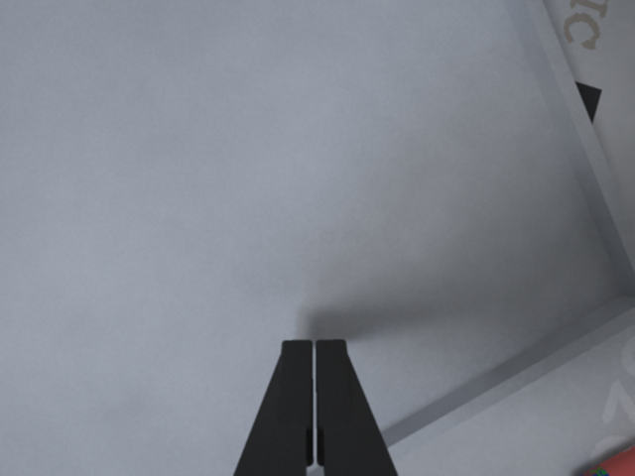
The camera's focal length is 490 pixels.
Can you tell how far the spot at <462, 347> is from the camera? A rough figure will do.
0.16m

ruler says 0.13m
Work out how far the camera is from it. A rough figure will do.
0.13m

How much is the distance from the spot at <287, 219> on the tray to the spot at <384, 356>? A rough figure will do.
0.04m

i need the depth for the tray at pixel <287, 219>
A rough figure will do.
0.12m

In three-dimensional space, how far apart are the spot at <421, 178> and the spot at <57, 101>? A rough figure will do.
0.09m

